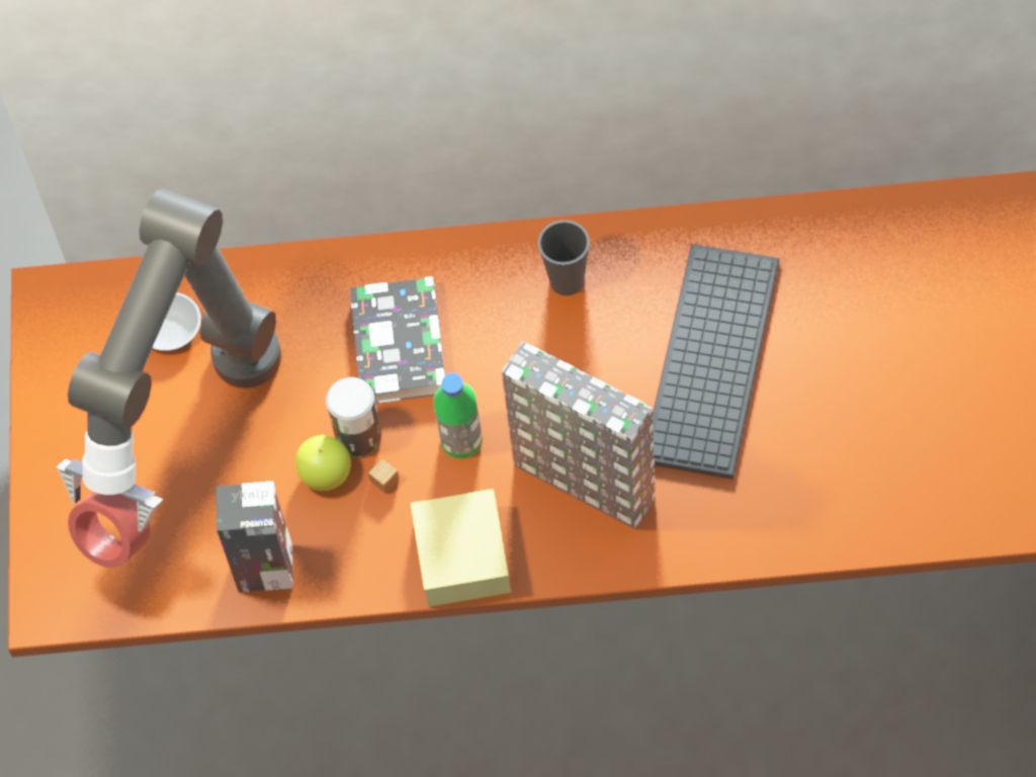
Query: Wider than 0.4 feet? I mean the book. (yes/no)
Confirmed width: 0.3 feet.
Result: No.
